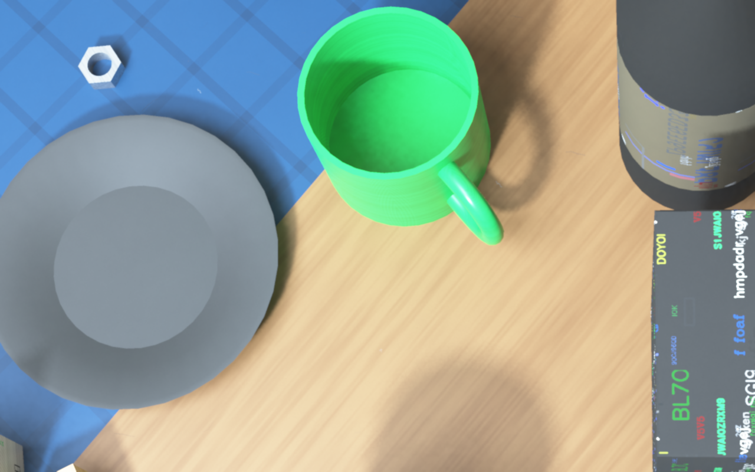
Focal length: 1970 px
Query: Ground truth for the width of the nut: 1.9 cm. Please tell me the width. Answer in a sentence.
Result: Width-wise, the nut comes in at 1.9 cm.
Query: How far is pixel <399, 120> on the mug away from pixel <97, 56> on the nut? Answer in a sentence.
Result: Measured point to point, pixel <399, 120> on the mug and pixel <97, 56> on the nut are 15.9 cm apart.
